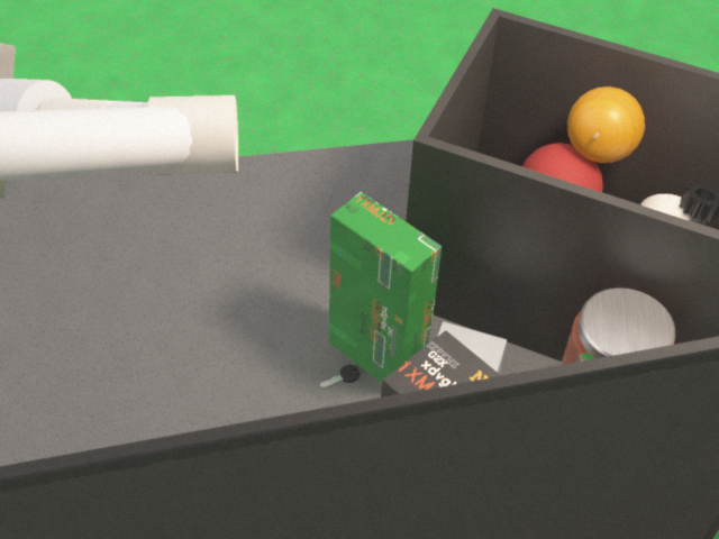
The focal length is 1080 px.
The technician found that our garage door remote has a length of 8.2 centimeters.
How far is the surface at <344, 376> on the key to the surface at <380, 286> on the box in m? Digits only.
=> 0.136
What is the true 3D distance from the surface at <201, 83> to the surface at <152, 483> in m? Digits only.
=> 1.868
